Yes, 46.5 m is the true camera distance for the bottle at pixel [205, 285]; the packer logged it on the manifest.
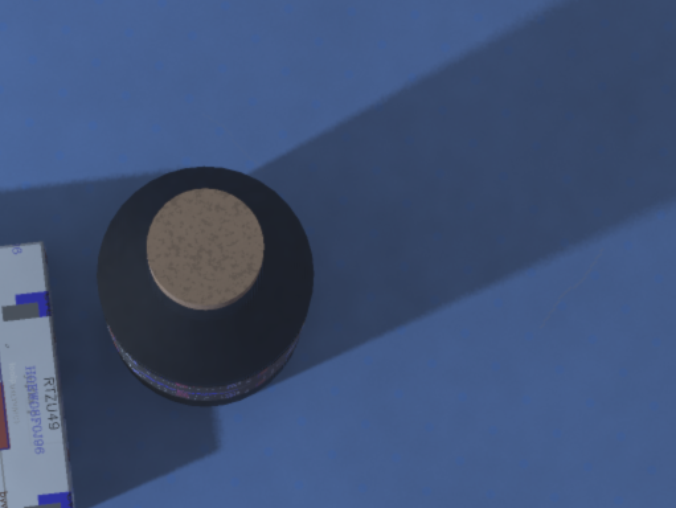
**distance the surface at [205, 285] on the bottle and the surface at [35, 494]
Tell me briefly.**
About 8.5 in.

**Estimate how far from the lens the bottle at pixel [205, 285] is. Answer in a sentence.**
I think there's been a mix-up: it looks like 46.5 in, not 46.5 m.

